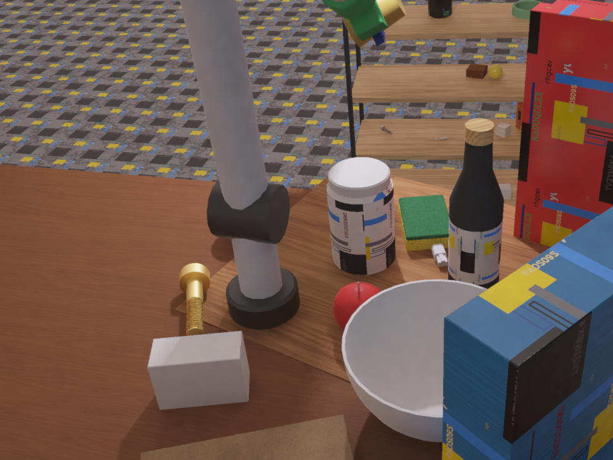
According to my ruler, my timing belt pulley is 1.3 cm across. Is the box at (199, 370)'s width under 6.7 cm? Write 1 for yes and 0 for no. 0
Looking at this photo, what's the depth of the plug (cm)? Somewhere near 95.7 cm.
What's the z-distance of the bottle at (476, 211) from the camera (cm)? Its depth is about 80.4 cm.
